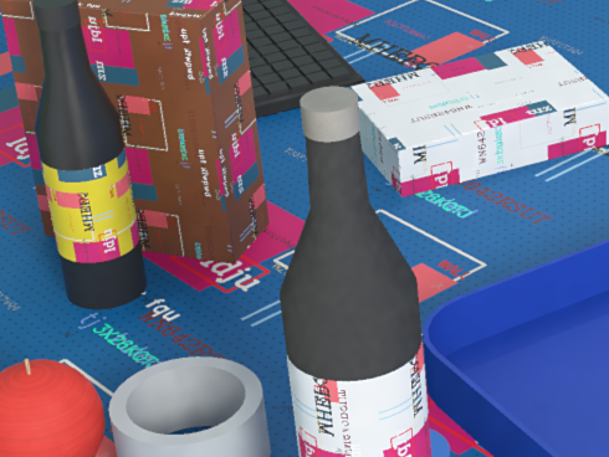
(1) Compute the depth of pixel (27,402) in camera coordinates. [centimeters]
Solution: 123
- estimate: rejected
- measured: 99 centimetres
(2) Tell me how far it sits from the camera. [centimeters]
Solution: 99
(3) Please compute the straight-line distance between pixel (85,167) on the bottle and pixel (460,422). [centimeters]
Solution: 26
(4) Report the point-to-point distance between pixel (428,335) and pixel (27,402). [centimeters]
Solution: 21
